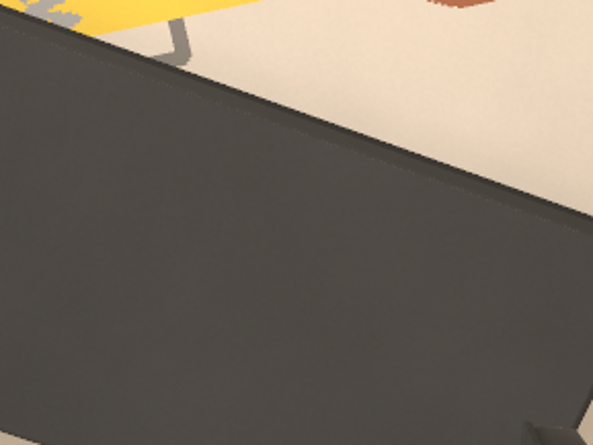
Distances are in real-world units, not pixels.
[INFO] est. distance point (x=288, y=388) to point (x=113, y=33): 6.9 cm
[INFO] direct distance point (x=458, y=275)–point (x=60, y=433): 7.6 cm
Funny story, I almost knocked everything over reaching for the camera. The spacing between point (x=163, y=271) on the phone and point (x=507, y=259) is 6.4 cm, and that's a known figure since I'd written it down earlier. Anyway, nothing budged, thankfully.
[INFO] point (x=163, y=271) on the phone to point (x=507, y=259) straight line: 6.4 cm
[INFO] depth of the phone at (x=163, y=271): 19.9 cm
